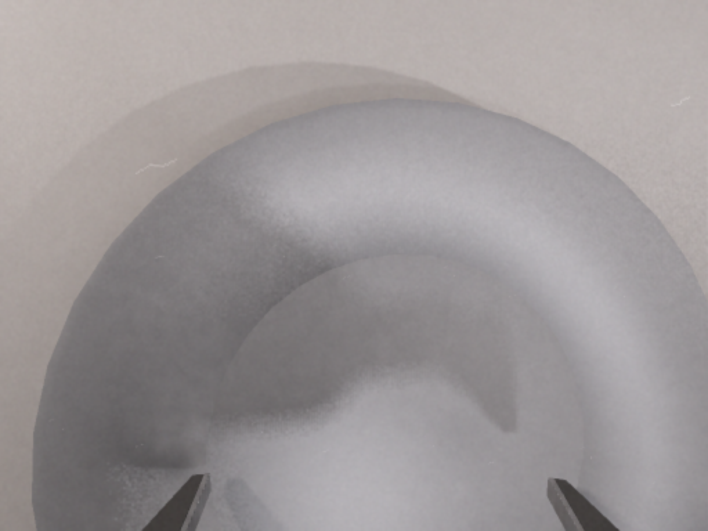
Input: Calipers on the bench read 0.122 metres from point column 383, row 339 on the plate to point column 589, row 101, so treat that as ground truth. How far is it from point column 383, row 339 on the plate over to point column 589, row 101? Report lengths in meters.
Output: 0.122
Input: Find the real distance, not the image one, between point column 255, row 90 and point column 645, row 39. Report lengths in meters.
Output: 0.153
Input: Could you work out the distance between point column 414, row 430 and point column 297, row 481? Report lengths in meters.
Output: 0.046
